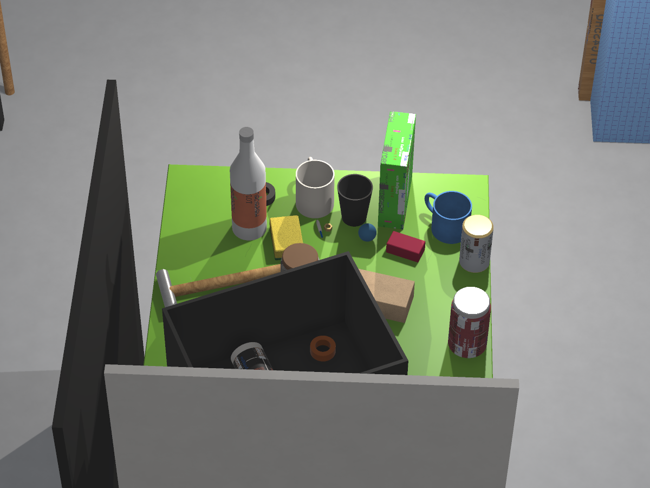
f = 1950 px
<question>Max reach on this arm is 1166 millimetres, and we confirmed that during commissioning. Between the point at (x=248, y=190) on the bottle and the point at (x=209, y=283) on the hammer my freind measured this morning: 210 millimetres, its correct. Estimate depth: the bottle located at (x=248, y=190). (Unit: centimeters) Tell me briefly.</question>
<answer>406 cm.</answer>
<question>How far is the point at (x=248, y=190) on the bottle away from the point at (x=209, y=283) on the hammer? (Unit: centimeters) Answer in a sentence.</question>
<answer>It comes to 21 cm.</answer>
